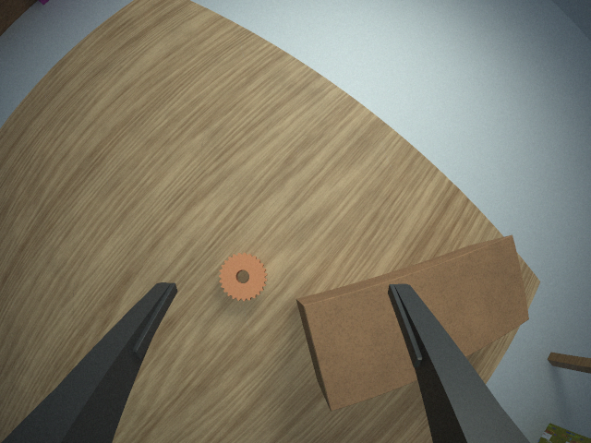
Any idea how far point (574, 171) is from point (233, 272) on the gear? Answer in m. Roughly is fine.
Roughly 2.12 meters.
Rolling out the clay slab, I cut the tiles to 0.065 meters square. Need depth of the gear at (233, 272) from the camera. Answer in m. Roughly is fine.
It's roughly 0.29 meters from the lens.
